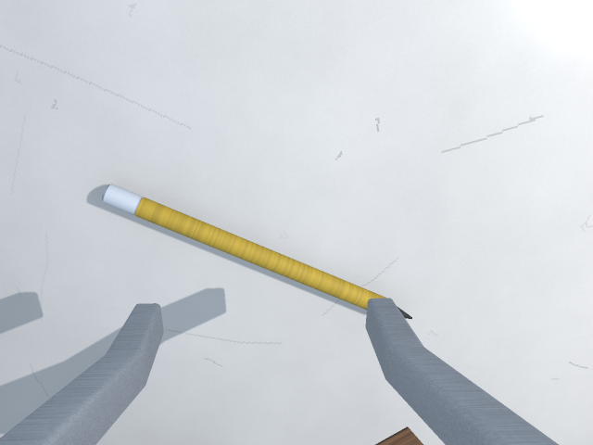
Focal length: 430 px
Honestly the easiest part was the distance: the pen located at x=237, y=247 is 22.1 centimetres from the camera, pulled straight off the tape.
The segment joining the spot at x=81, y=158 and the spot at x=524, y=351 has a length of 27.6 centimetres.
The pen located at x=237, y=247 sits 22.1 centimetres from the camera.
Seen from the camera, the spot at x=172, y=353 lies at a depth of 25.4 centimetres.
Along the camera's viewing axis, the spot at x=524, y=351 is 27 centimetres out.
